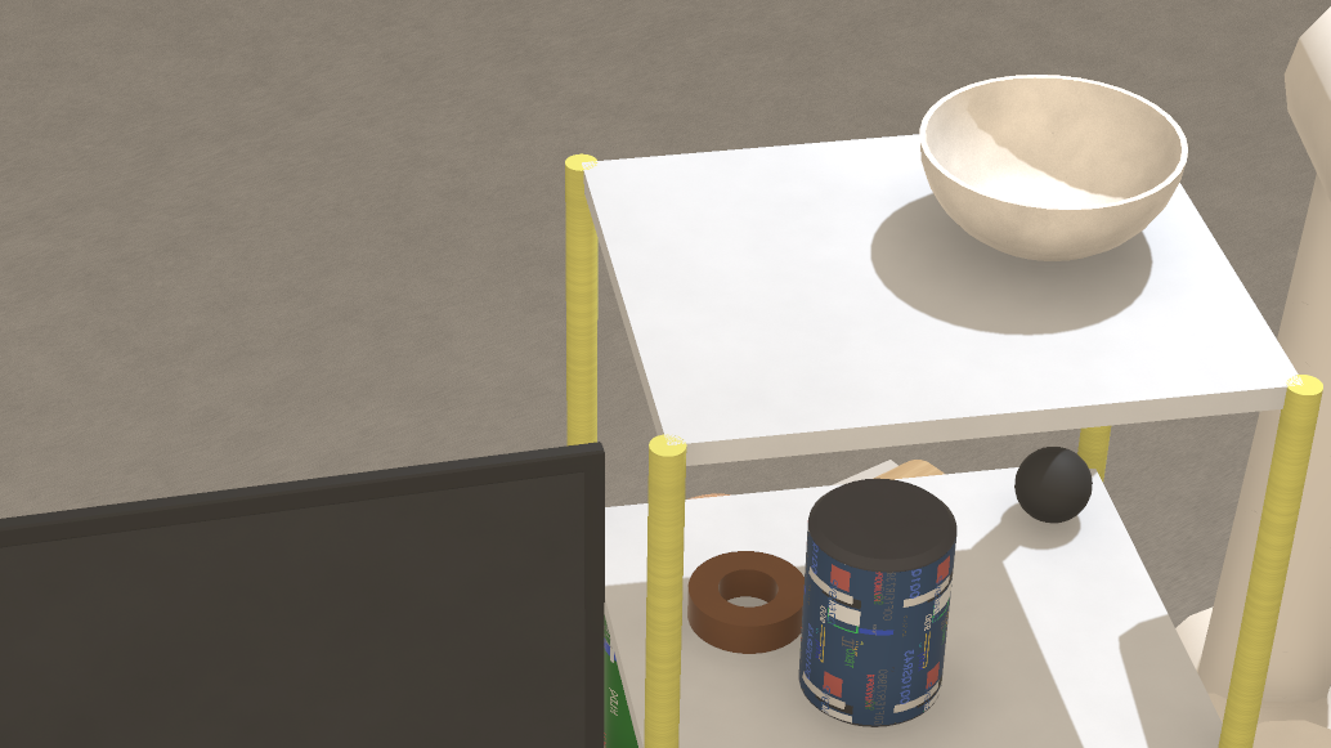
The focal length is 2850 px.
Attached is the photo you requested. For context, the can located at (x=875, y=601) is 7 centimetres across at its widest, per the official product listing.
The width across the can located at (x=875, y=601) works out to 7 centimetres.
